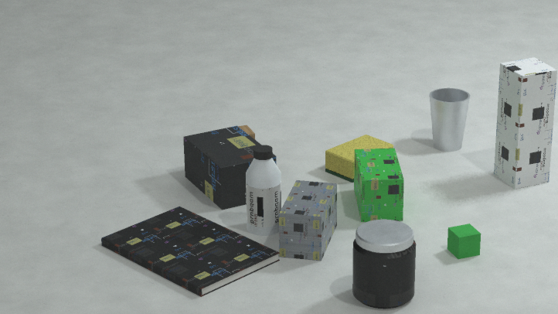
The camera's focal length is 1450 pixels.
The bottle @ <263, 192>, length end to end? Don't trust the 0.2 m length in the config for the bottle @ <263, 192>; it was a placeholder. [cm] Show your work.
Distance ≈ 224.8 cm
Endpoints: (263, 145), (263, 235)
Span in pixels = 235 − 145 = 90 px
Actual span = distance × span in pixels ÷ focal length = 224.8 × 90 ÷ 1450 = 14.0 cm
